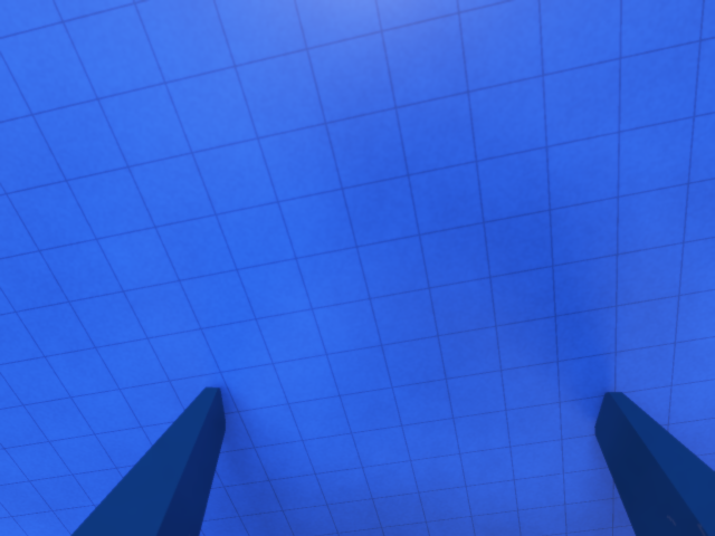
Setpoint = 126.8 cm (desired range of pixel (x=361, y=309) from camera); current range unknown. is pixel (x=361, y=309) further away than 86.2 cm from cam no
